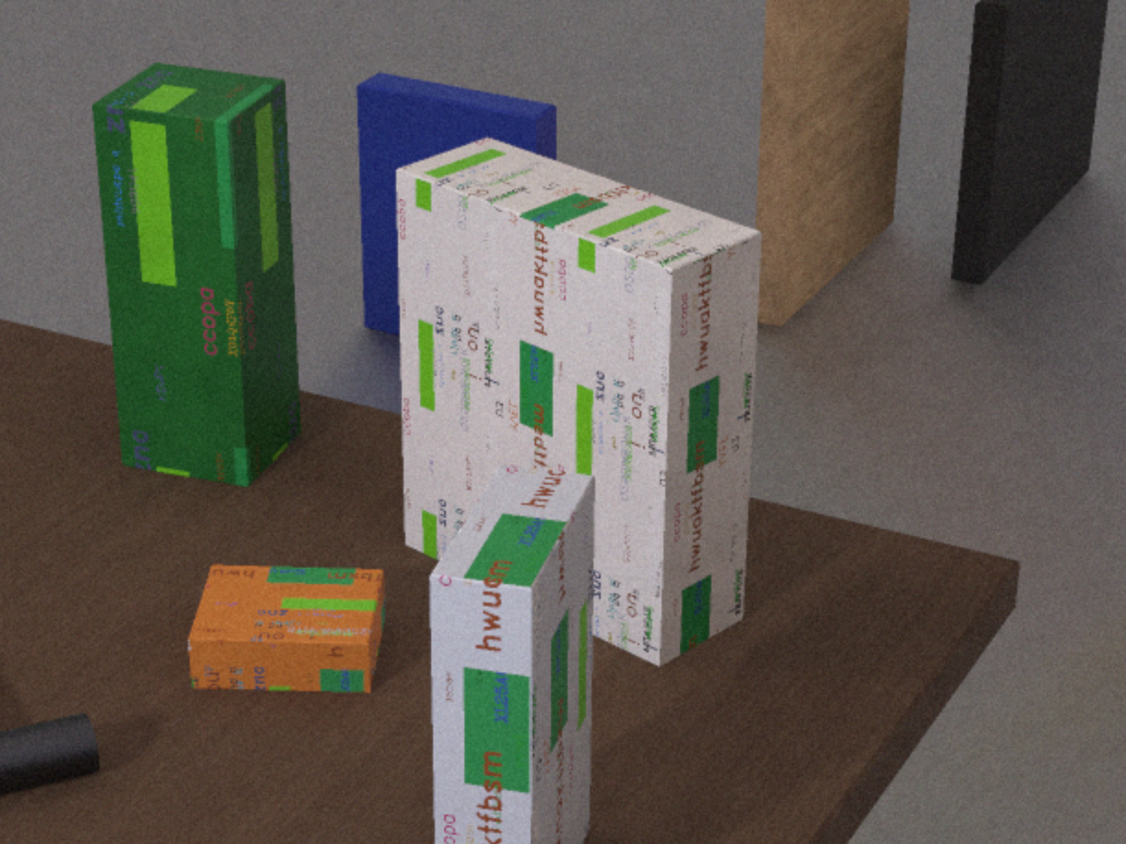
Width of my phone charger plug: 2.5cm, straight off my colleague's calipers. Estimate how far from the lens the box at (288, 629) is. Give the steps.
Physical span ≈ 8.5 cm
Edges: (194, 626), (380, 631)
Span in pixels = √((380 − 194)² + (631 − 626)²) = 186 px
Focal length ≈ 2630 px
Depth = focal length × physical span ÷ span in pixels = 2630 × 8.5 ÷ 186 = 120.2 cm
